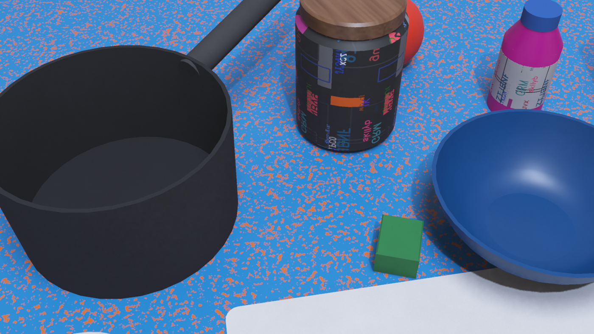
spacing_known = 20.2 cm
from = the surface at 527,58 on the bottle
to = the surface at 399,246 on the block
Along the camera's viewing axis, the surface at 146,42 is 65.8 cm out.
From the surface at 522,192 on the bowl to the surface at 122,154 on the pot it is 32.7 cm.
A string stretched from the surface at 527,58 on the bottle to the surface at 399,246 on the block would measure 20.2 cm.
